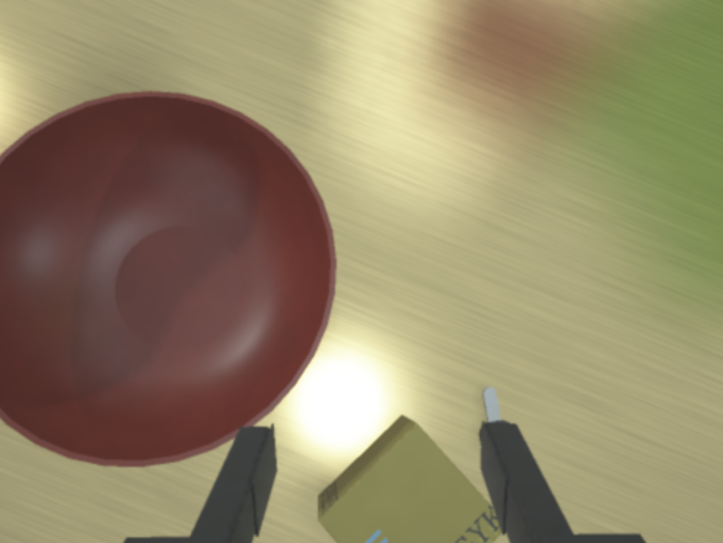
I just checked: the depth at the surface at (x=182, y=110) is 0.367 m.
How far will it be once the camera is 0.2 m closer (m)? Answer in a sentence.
Going by the figure you gave, it's 0.167 m.

